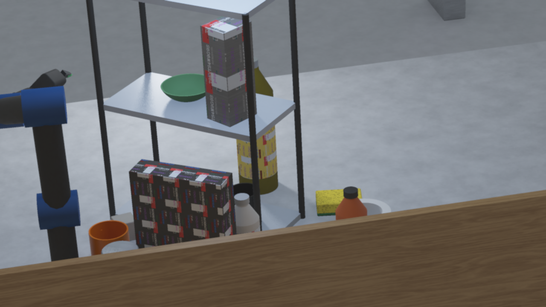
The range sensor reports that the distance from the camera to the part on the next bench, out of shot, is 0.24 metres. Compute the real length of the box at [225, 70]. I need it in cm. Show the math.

Depth ~ 319.6 cm
Edge pixels: (220, 16), (228, 127)
Size in pixels = sqrt((228 - 220)**2 + (127 - 16)**2) = 111 px
Focal length ~ 1590 px
True size = depth * size in pixels / focal length = 319.6 * 111 / 1590 = 22.3 cm
